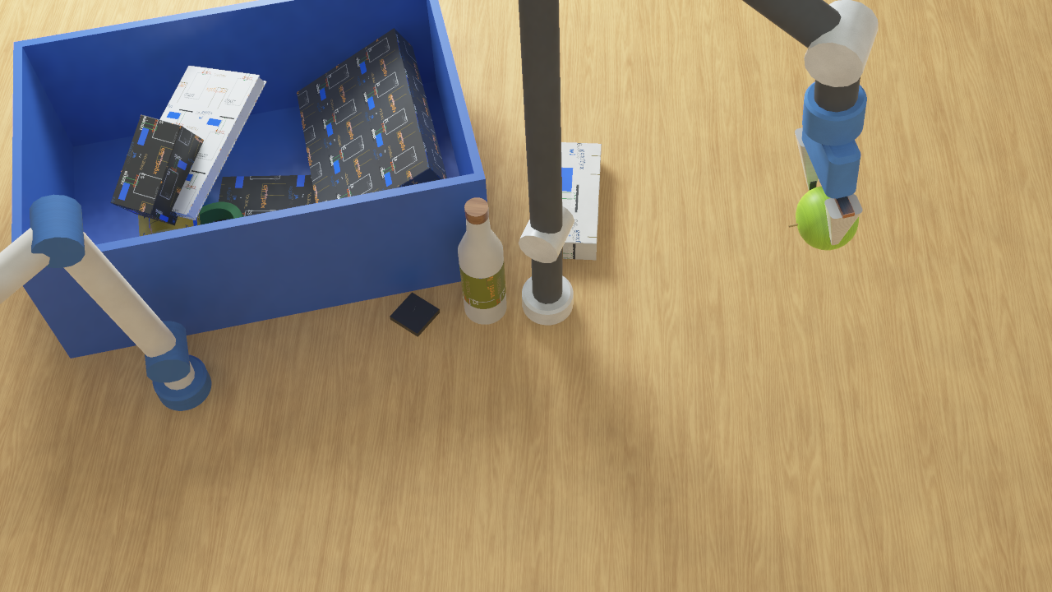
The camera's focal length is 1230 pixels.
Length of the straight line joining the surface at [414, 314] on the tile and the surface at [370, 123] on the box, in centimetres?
29 centimeters
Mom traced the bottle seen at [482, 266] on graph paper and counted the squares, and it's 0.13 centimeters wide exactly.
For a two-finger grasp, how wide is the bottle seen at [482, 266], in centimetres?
I think there's been a mix-up: it looks like 6 centimeters, not 0.13 centimeters.
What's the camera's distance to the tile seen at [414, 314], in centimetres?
172 centimeters
